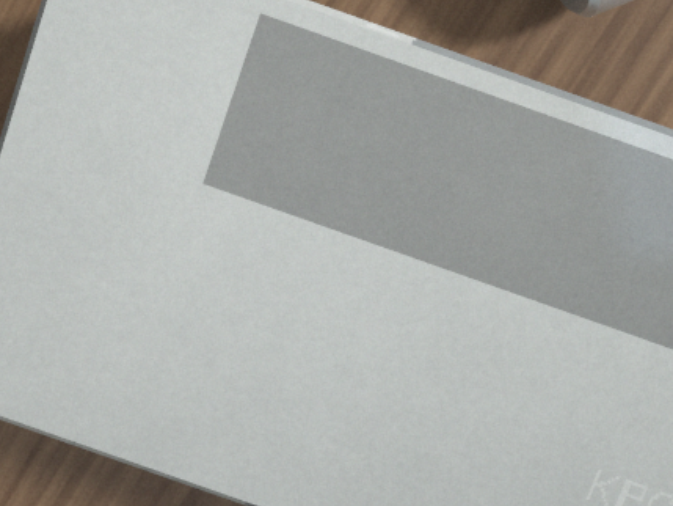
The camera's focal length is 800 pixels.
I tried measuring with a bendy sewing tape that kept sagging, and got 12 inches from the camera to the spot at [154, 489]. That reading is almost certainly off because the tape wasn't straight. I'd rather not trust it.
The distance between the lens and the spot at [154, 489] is 5 inches.
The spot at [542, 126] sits 3 inches from the camera.
